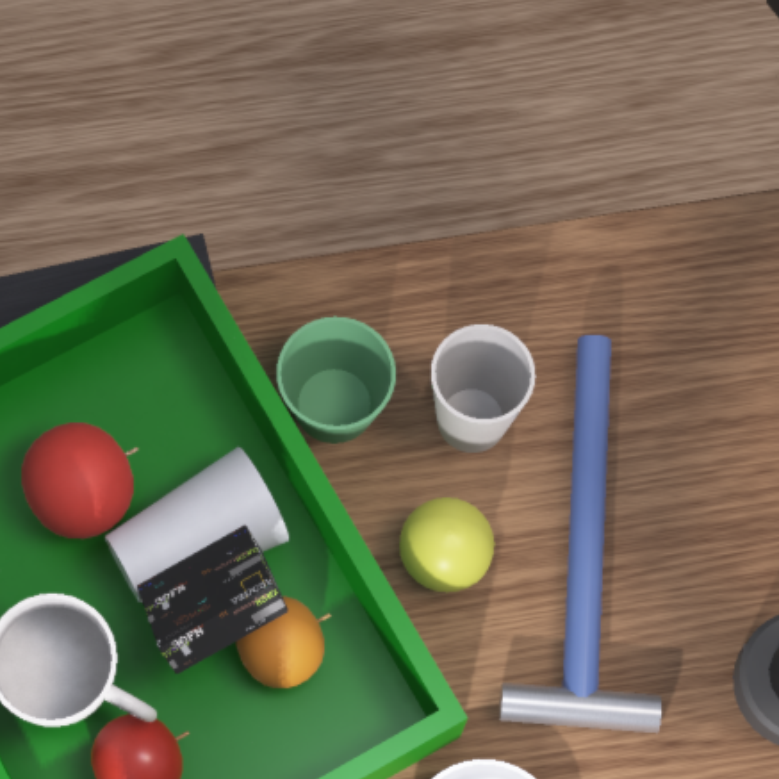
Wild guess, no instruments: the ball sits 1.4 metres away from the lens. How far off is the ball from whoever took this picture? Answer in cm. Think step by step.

Physical span: about 6.4 cm
Opposite edges: (400, 544), (492, 544)
Span in pixels = 492 - 400 = 92 px
Focal length: about 2440 px
Distance from the camera = focal length * physical span / span in pixels = 2440 * 6.4 / 92 = 169.7 cm
